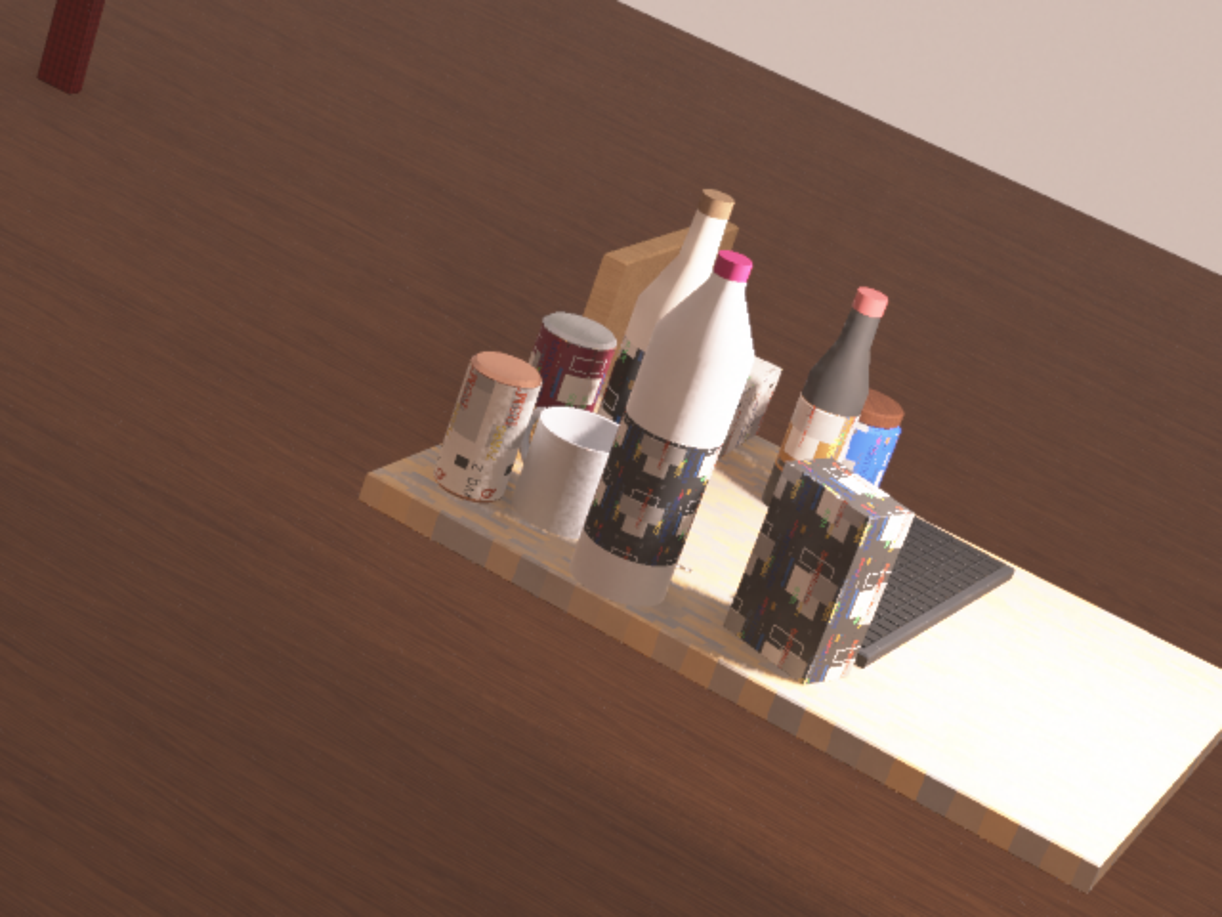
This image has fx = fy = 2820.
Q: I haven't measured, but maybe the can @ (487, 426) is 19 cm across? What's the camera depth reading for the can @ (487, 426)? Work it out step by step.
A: True span ≈ 6.4 cm
Edges: (453, 416), (522, 439)
Apparent span = √((522 − 453)² + (439 − 416)²) = 73 px
Depth = focal length × true span ÷ apparent span = 2820 × 6.4 ÷ 73 = 247.2 cm
